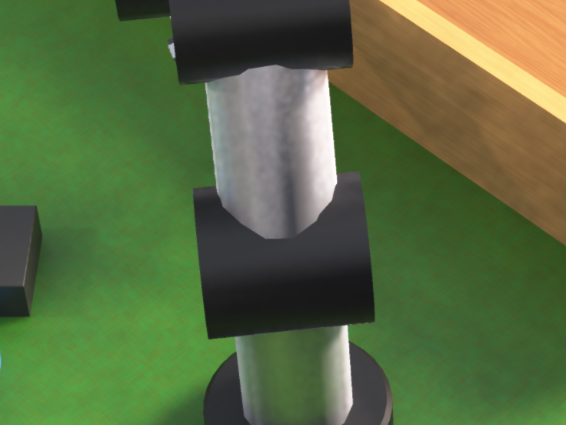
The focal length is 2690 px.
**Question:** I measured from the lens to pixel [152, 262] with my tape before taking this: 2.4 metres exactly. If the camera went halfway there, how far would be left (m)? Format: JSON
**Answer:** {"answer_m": 1.2}

